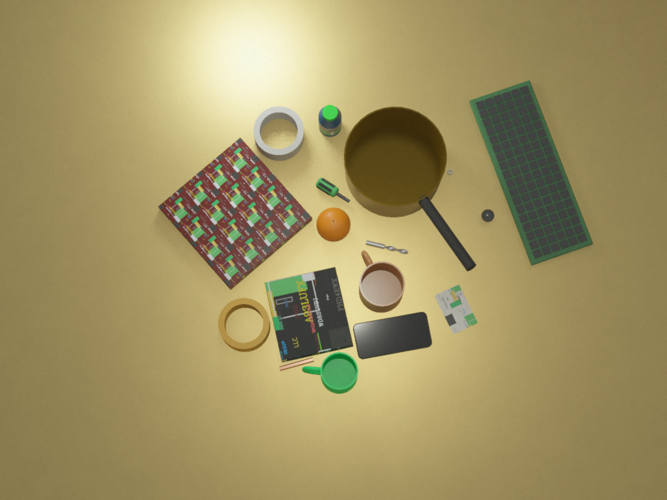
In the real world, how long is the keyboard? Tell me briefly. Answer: 0.36 meters end to end.
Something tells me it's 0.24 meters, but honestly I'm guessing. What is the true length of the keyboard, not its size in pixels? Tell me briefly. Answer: 0.36 meters, roughly.
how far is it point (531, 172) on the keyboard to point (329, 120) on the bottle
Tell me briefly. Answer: I'd say 0.42 meters.
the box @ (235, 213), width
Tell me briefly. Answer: Just about 0.22 meters.
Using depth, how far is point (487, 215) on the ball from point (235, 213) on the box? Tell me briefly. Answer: That's roughly 0.5 meters.
